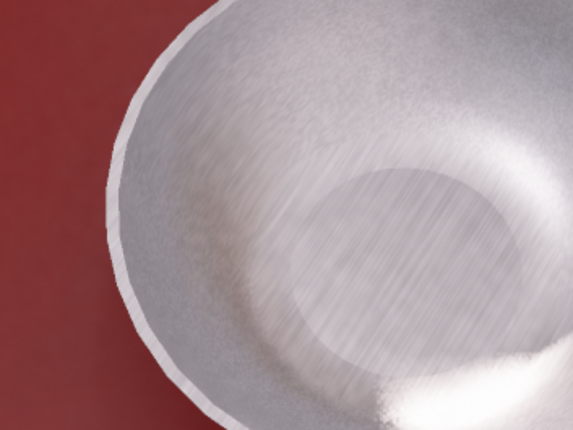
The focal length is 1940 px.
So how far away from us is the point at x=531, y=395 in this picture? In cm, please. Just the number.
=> 48.4
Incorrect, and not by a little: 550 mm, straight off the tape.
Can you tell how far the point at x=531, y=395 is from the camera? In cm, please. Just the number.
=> 55
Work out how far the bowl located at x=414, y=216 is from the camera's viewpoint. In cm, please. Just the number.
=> 58.4
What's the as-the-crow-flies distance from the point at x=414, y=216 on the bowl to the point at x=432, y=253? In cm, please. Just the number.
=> 1.3
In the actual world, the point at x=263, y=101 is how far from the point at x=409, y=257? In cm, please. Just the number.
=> 6.4
